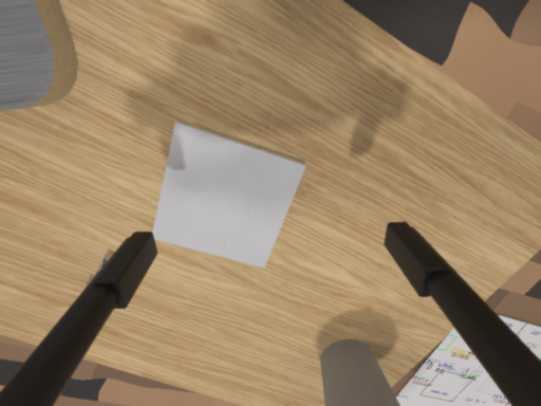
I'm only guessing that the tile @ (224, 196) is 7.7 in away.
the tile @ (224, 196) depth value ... 7.3 in
